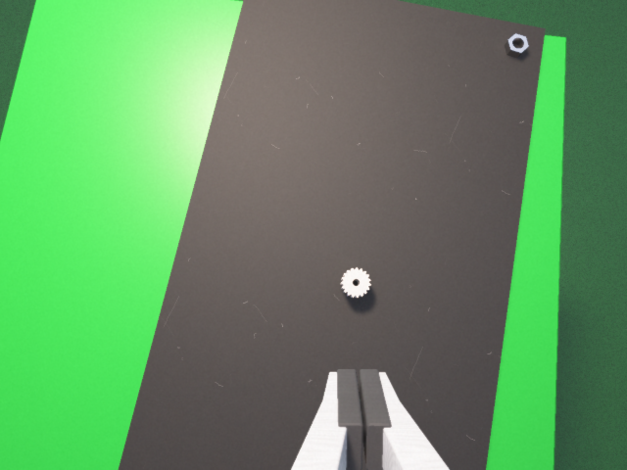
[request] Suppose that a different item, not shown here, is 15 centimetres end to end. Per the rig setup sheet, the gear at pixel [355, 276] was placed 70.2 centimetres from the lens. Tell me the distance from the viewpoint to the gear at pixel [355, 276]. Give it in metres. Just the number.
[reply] 0.702
